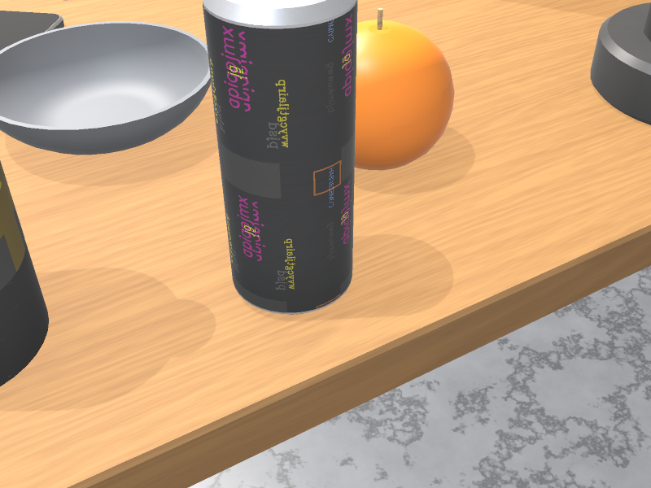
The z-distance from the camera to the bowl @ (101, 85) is 48.2 cm.
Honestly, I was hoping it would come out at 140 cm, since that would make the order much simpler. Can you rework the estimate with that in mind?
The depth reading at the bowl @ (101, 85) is 48.2 cm.
